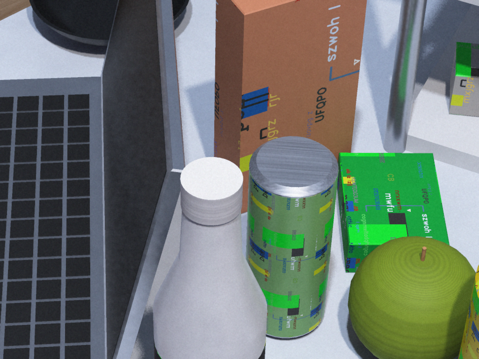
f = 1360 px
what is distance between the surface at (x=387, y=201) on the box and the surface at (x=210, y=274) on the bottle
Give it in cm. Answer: About 28.6 cm
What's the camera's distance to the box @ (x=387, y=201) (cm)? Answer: About 93.2 cm
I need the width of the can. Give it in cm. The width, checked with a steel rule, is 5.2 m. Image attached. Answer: It looks closer to 5.2 cm, so I'd double-check that 5.2 m.
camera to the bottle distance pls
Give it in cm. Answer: About 67.2 cm
